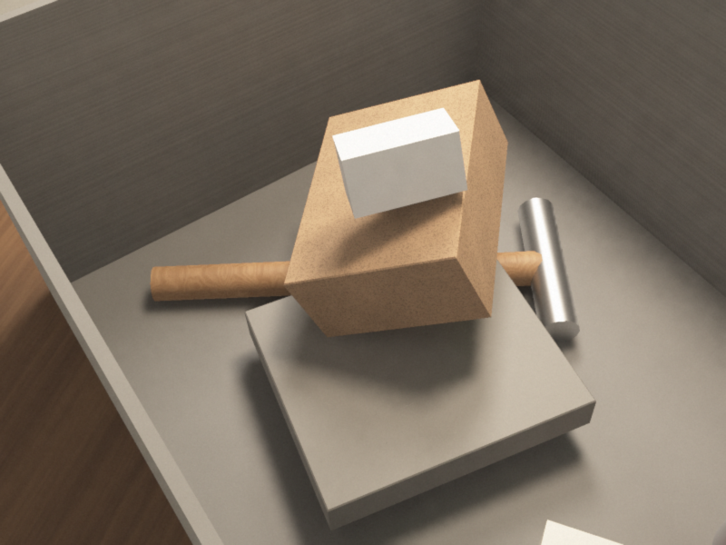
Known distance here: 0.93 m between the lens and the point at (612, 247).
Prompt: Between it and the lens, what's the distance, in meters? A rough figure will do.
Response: 0.93 m

